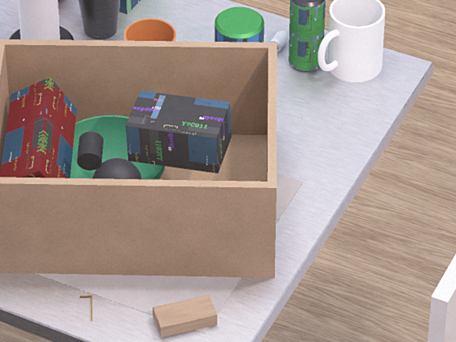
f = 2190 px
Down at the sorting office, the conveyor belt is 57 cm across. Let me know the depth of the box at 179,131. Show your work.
True size ≈ 14.5 cm
Edges: (126, 124), (230, 138)
Size in the image = √((230 − 126)² + (138 − 124)²) = 105 px
Distance = focal length × true size / size in the image = 2190 × 14.5 / 105 = 302.4 cm
